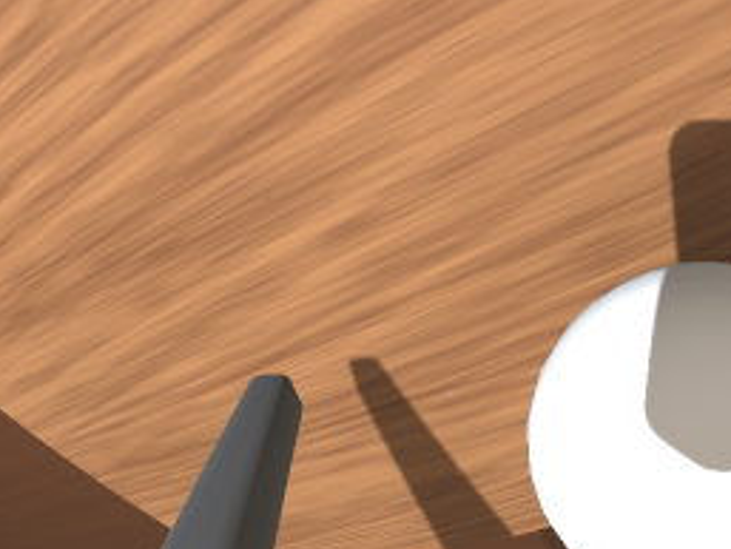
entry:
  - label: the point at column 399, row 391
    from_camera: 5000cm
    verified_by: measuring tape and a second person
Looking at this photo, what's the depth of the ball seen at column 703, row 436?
Roughly 9cm.
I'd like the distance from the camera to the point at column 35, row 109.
Roughly 12.3cm.
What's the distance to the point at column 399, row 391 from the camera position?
Roughly 16.1cm. The 5000cm figure must have the wrong number or unit.
